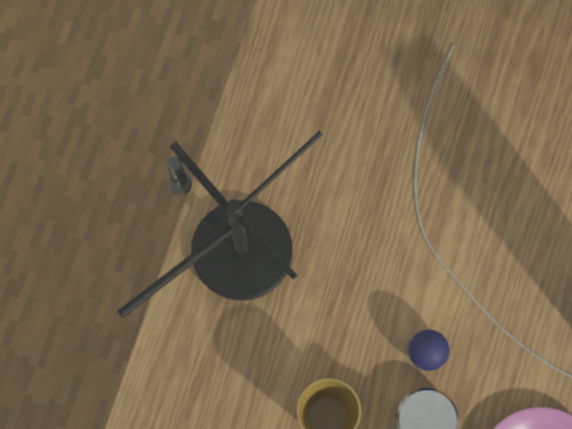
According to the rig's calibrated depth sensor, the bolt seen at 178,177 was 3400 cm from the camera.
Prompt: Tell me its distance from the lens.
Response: That 3400 cm doesn't fit this picture. I'd estimate 182 cm.

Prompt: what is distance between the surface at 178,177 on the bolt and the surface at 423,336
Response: about 39 cm

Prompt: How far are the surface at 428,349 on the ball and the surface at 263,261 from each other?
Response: about 26 cm

